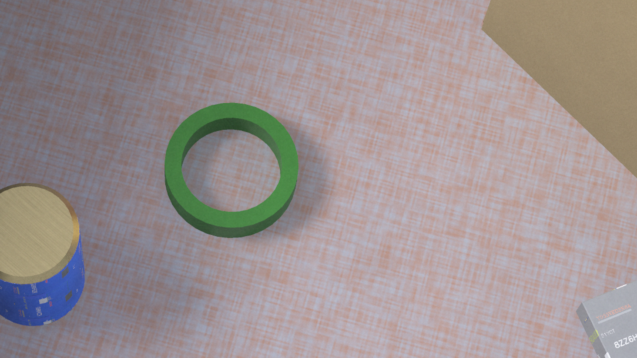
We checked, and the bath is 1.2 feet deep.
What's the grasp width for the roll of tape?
About 0.3 feet.

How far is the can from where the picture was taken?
About 4.4 feet.

